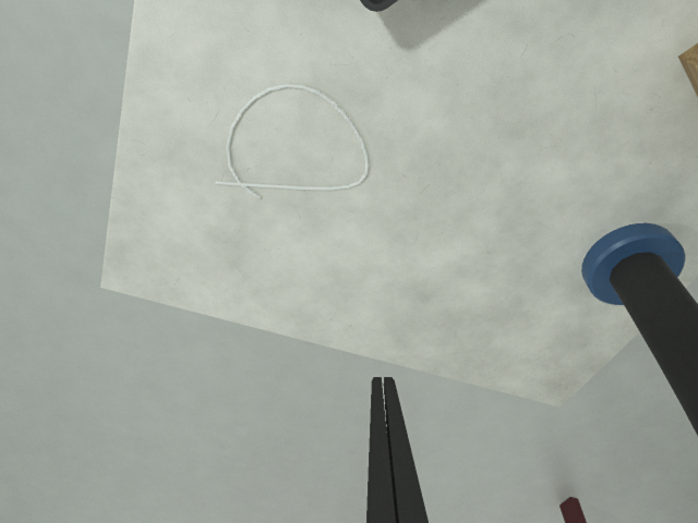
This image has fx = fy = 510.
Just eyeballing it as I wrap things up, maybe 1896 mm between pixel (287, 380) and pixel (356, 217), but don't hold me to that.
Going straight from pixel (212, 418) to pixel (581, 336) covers 1653 mm.
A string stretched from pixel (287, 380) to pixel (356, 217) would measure 1421 mm.
